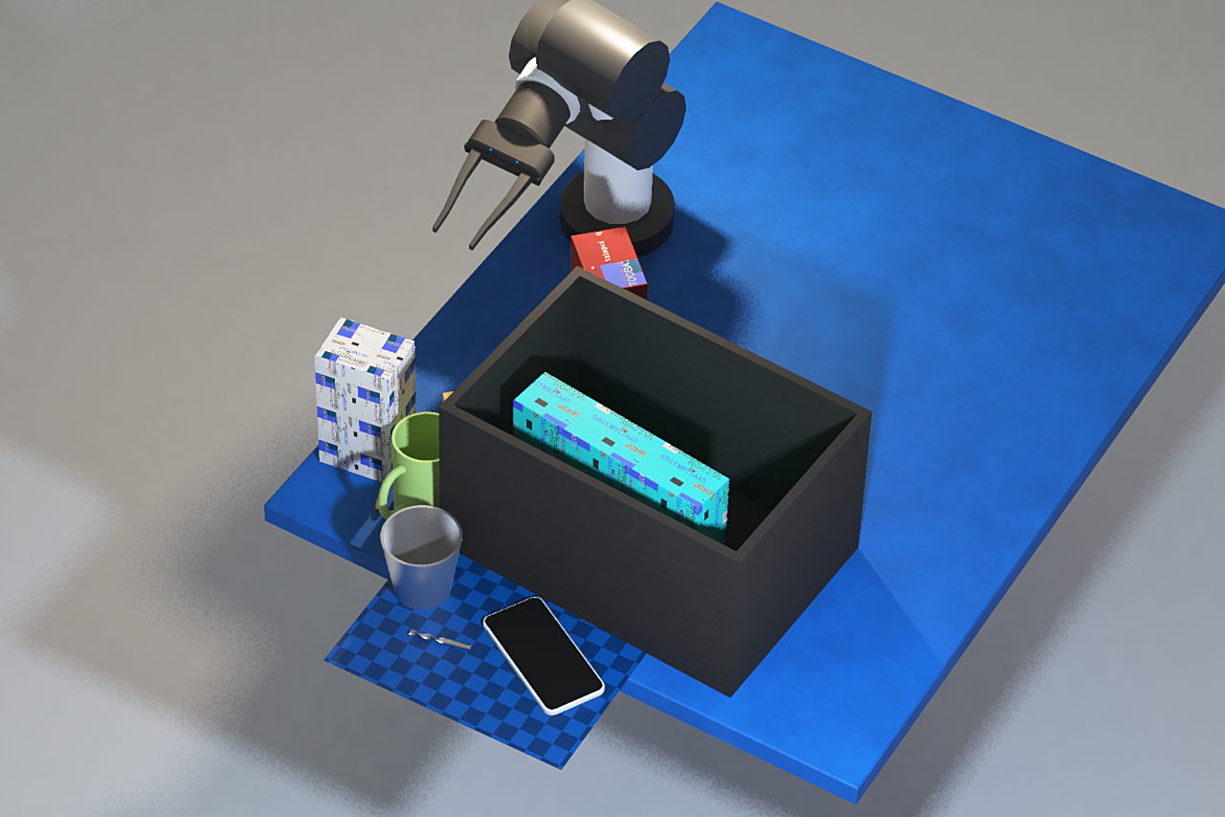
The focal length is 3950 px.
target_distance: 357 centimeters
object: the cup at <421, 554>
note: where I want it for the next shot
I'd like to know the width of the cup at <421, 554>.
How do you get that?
Depth ≈ 421.8 cm
Opposite edges: (386, 557), (457, 557)
Span in pixels = 457 - 386 = 71 px
Real span = depth × span in pixels / focal length = 421.8 × 71 / 3950 = 7.6 cm
